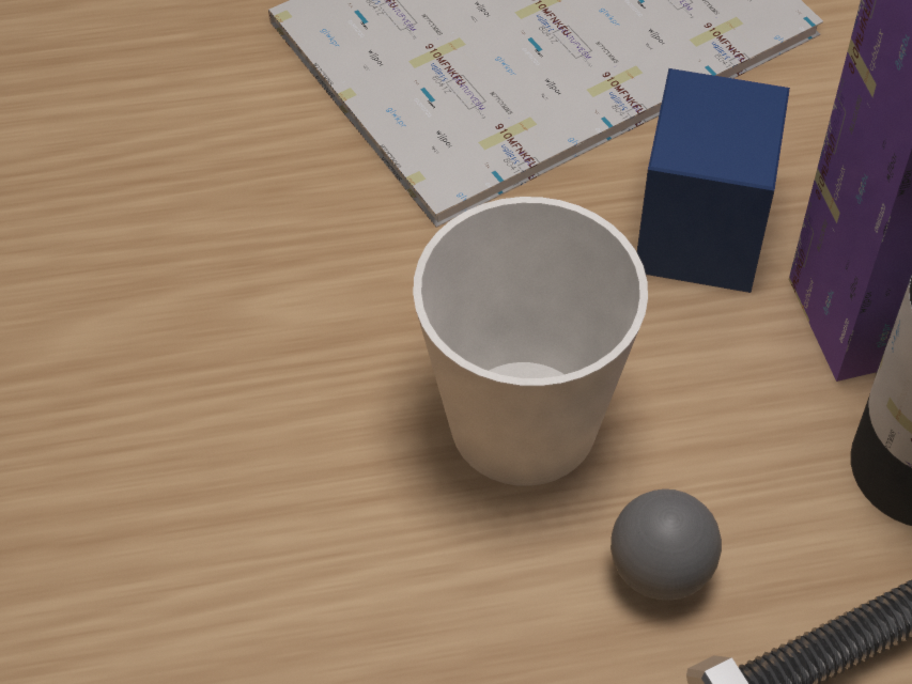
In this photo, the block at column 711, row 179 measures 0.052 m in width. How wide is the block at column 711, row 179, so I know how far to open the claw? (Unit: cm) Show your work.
Real span = 5.2 cm (as stated)
Answer: 5.2 cm
